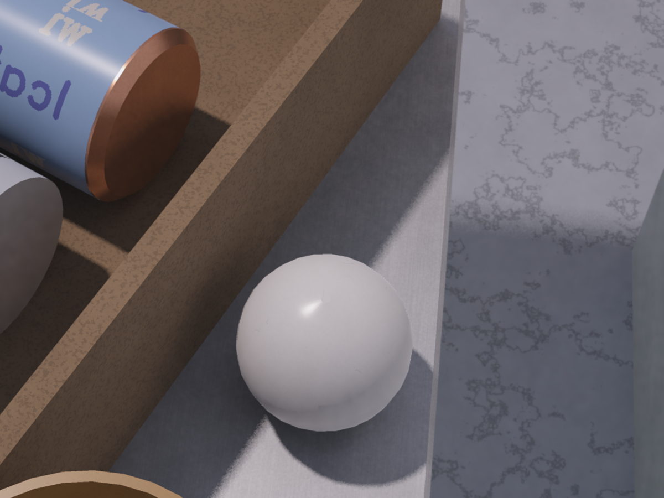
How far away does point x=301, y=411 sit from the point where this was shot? About 42.7 centimetres.
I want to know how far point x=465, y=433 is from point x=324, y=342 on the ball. About 99 centimetres.
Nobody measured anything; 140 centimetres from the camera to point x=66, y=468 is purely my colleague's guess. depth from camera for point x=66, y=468 About 41.6 centimetres.
